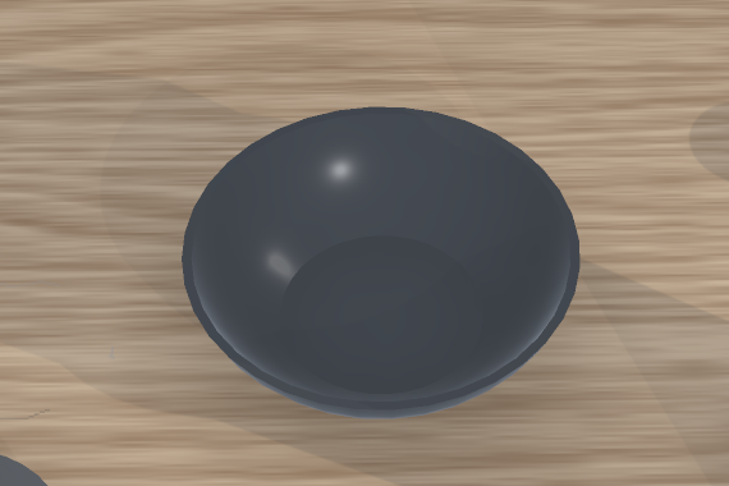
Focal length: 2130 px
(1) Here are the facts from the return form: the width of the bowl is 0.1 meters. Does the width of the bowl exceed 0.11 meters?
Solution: no
